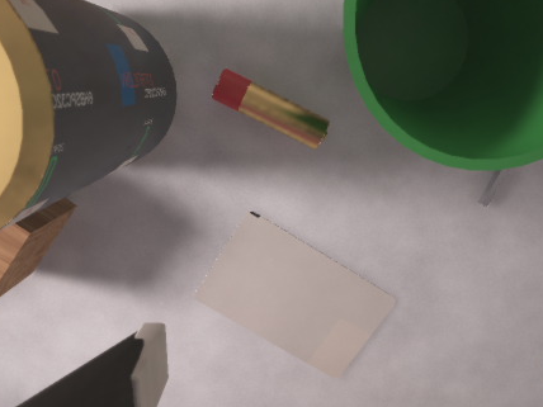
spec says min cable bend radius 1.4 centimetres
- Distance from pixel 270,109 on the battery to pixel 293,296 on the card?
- The distance is about 9.2 centimetres.
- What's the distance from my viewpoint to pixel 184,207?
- I'd estimate 23 centimetres.
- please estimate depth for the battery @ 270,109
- 20.3 centimetres from the camera.
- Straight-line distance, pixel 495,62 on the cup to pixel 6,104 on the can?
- Estimated: 16.2 centimetres.
